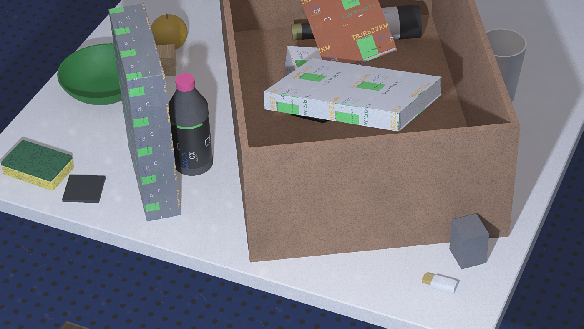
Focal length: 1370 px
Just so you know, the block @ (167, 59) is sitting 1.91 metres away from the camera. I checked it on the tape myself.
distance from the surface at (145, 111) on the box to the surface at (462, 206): 0.39 metres
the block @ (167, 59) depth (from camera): 1.91 metres
